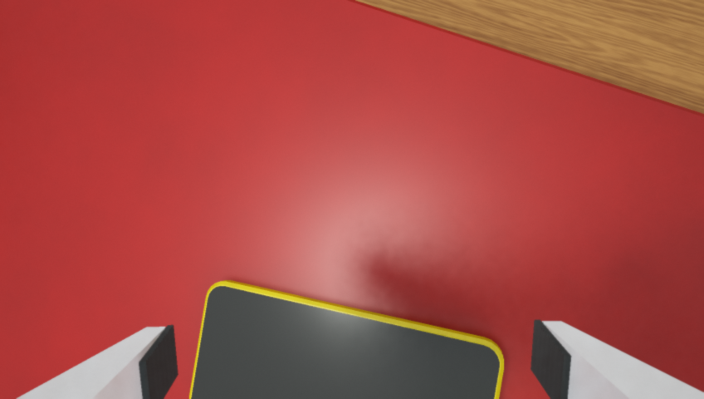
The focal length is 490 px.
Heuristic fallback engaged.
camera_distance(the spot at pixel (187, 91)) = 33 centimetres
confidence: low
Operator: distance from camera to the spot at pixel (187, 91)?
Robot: Approx. 26 centimetres
